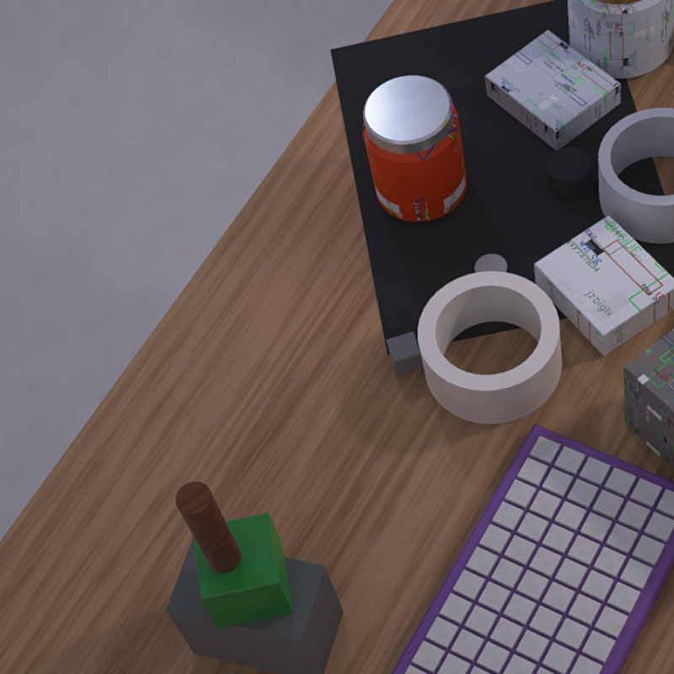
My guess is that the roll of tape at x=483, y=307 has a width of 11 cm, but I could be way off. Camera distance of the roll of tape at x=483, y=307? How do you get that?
Real size ≈ 9.8 cm
Edges: (420, 352), (559, 342)
Apparent size = √((559 - 420)² + (352 - 342)²) = 139 px
Focal length ≈ 1550 px
Distance from the camera = focal length · real size / apparent size = 1550 · 9.8 / 139 = 109.3 cm
